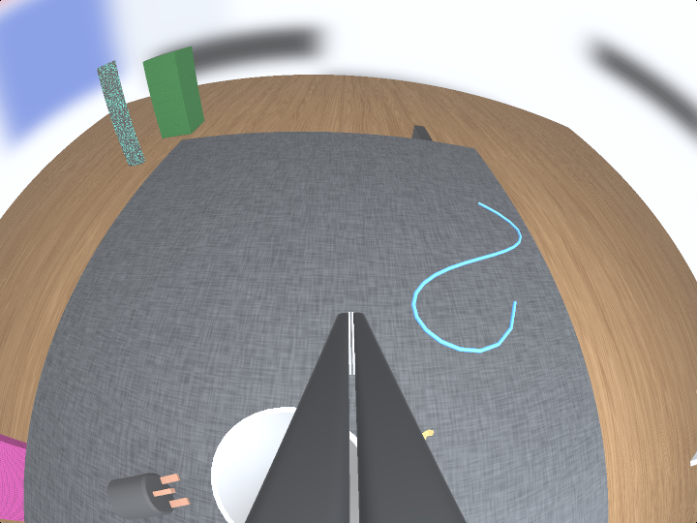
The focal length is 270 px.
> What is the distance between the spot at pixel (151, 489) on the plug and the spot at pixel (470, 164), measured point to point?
66.4 centimeters
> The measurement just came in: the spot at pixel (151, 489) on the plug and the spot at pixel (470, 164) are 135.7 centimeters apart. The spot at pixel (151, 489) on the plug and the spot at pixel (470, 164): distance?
135.7 centimeters
